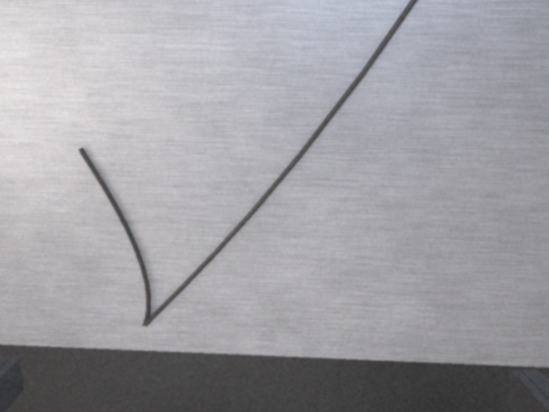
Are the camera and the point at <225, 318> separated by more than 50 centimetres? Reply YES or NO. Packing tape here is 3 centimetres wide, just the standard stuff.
NO
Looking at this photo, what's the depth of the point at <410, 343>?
Looks like 39 centimetres.
